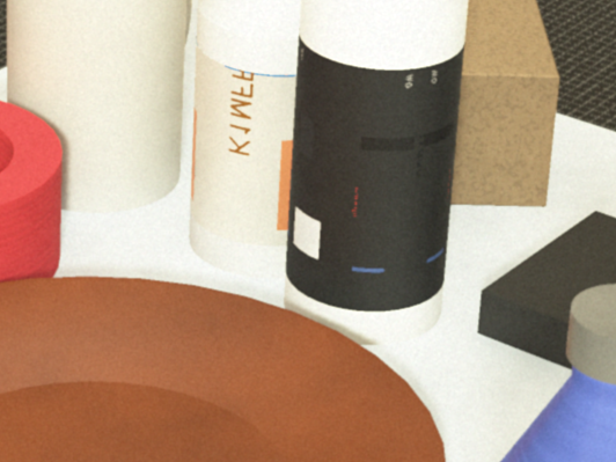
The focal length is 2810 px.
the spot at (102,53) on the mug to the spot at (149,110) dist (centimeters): 3.6
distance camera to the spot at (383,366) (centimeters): 105.1
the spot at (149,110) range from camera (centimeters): 117.8
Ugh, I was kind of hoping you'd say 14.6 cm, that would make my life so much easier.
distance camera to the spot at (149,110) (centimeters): 117.8
